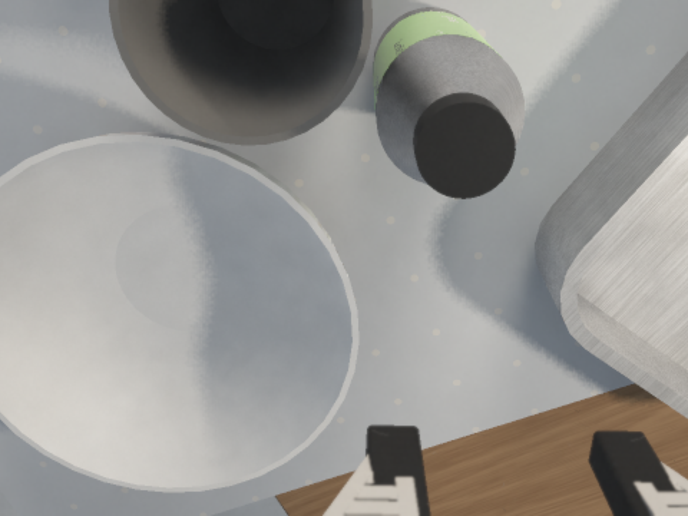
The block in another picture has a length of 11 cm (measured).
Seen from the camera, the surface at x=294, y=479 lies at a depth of 45.3 cm.
